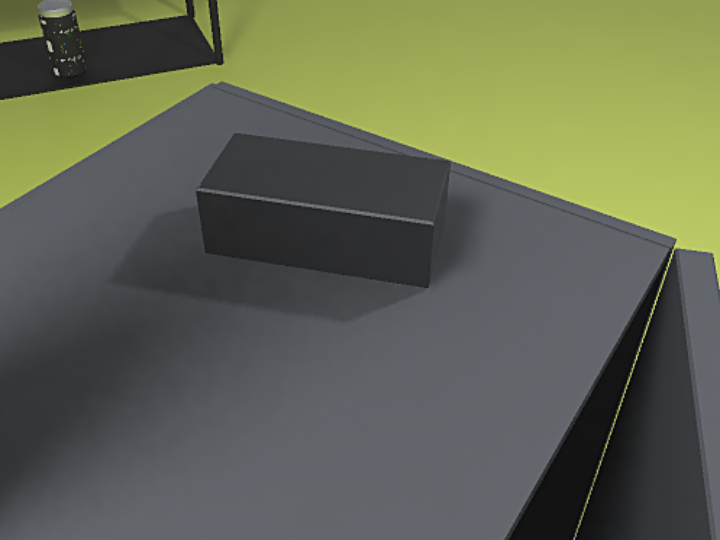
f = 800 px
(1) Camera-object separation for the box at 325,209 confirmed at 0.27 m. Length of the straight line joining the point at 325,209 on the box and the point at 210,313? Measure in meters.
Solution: 0.053 m
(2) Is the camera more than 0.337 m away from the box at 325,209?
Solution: no
